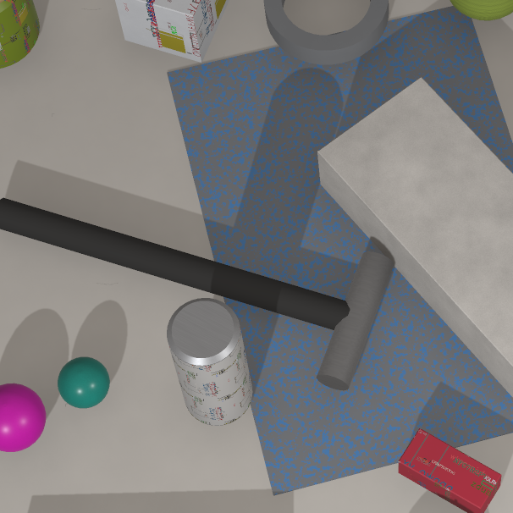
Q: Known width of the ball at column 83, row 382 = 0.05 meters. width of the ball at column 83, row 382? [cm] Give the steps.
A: True size = 5.0 cm (given)
No estimate is needed, so the answer is 5.0 cm.
